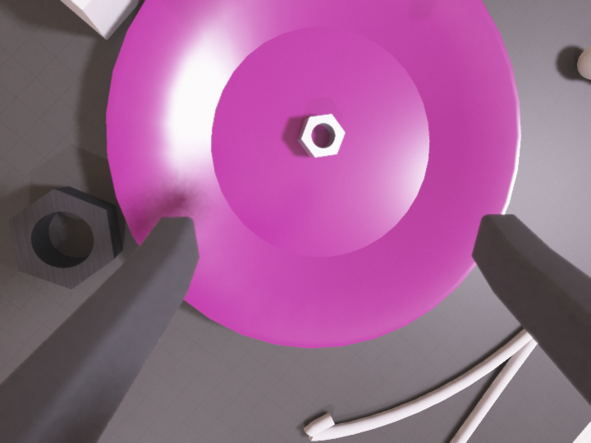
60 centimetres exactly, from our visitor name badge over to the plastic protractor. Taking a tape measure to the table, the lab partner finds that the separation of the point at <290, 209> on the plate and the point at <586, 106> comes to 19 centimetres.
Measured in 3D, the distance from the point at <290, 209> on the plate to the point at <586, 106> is 19 centimetres.
